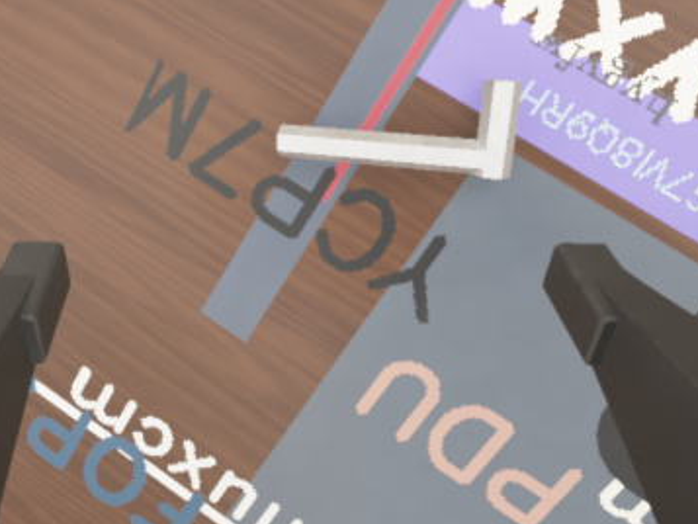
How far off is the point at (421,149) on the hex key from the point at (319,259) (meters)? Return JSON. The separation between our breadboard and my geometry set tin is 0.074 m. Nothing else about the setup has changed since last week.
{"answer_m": 0.035}
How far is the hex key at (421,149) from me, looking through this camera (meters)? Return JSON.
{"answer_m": 0.141}
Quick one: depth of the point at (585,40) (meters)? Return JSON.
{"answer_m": 0.136}
